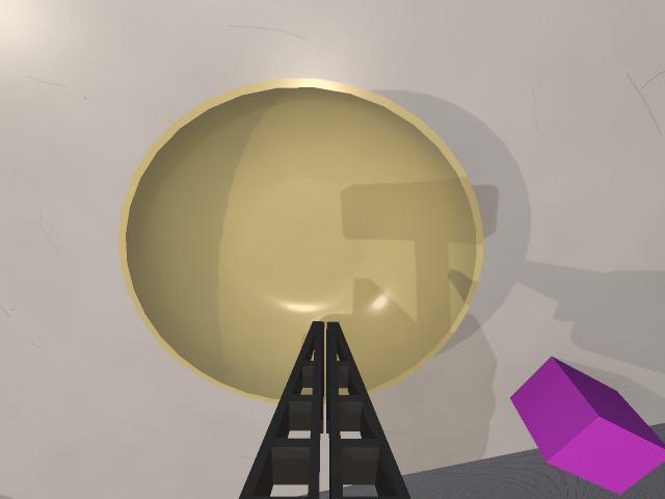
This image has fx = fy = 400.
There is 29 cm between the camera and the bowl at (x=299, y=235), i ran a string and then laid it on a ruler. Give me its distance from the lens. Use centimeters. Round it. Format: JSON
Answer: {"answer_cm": 29}
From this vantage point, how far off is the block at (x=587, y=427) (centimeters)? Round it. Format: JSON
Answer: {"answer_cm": 30}
